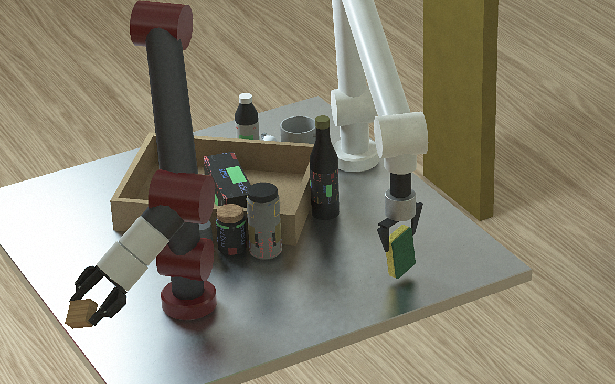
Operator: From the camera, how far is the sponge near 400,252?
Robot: 353 centimetres
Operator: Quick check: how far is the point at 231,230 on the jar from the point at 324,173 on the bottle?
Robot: 24 centimetres
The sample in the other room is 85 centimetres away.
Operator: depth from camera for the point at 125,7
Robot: 682 centimetres
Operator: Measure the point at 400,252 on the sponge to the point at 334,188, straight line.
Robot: 29 centimetres
